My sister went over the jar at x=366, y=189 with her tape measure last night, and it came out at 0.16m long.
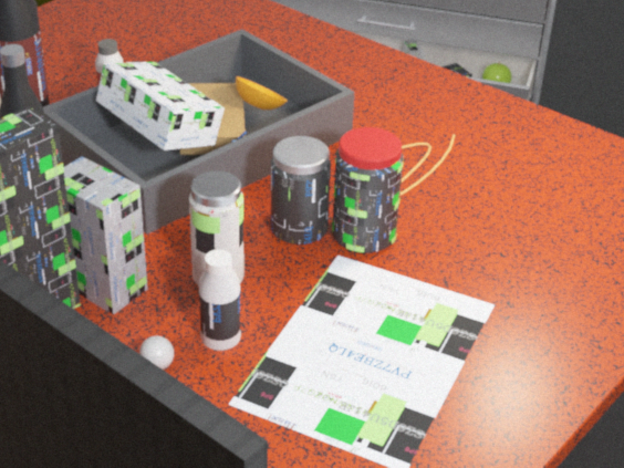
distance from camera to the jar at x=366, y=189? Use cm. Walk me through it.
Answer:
Physical size ≈ 16.0 cm, as given
Opposite edges: (364, 252), (371, 128)
Apparent size = √((371 − 364)² + (252 − 128)²) = 124 px
Focal length ≈ 1120 px
Depth = focal length × physical size / apparent size = 1120 × 16.0 / 124 = 144.5 cm
